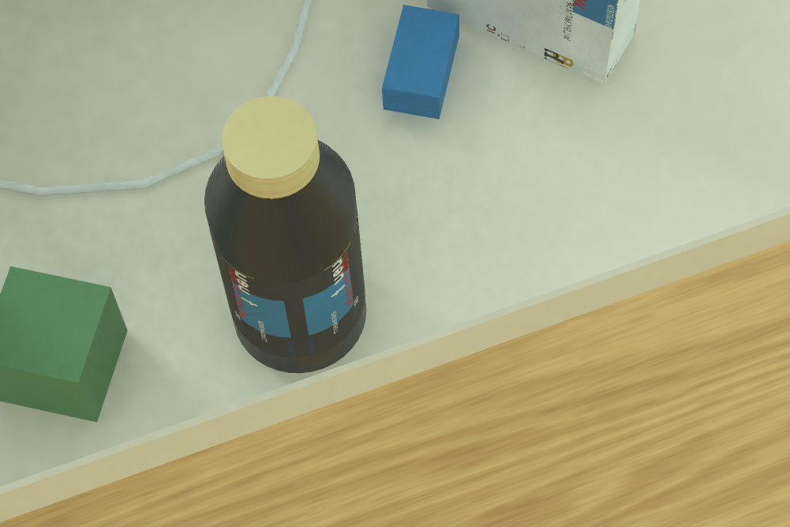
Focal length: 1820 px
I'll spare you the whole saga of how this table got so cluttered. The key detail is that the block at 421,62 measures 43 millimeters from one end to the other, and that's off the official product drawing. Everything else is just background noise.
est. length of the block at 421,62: 43 millimeters
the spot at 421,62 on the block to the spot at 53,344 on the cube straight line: 183 millimeters
